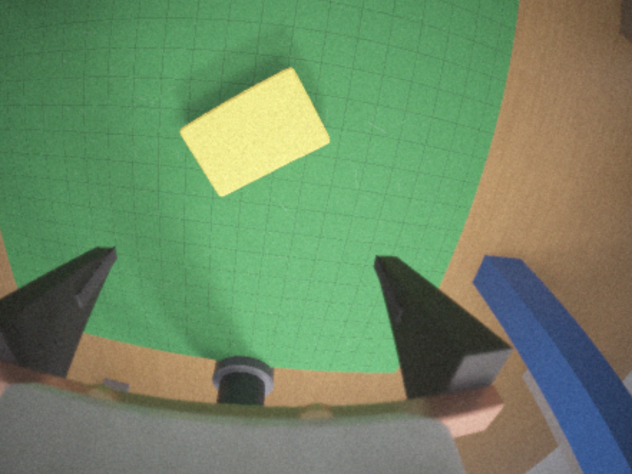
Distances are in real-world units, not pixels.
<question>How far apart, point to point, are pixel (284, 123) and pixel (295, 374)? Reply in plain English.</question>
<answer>The distance from pixel (284, 123) to pixel (295, 374) is 1738 millimeters.</answer>
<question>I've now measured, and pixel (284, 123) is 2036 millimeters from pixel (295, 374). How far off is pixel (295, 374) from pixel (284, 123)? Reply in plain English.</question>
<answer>The distance from pixel (284, 123) to pixel (295, 374) is 2036 millimeters.</answer>
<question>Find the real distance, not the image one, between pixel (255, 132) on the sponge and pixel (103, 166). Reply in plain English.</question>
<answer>As the crow flies, pixel (255, 132) on the sponge to pixel (103, 166) is 204 millimeters.</answer>
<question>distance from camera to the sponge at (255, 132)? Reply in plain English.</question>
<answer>The distance between the lens and the sponge at (255, 132) is 318 millimeters.</answer>
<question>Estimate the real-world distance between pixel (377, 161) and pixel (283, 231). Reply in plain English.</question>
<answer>The 3D distance between pixel (377, 161) and pixel (283, 231) comes to 142 millimeters.</answer>
